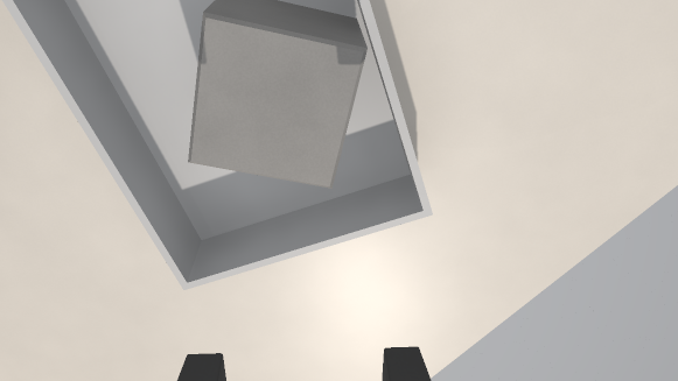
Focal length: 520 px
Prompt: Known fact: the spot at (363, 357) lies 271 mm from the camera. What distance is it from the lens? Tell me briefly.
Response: Based on your figure, 271 mm.

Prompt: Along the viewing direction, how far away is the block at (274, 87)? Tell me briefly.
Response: 151 mm.

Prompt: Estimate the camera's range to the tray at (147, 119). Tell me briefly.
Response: 202 mm.

